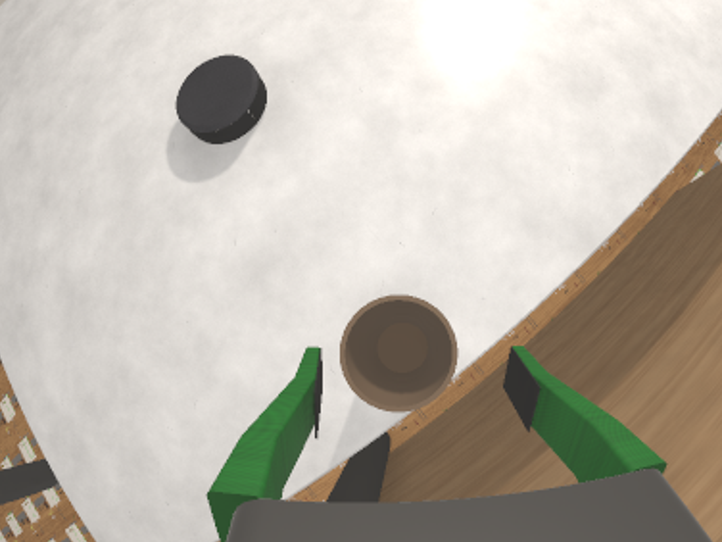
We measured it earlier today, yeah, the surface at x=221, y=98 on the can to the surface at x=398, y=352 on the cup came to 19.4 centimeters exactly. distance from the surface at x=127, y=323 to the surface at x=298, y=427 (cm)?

22.8 centimeters

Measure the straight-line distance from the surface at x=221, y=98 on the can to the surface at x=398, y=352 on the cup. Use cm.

19.4 centimeters

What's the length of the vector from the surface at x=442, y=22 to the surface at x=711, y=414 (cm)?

32.6 centimeters

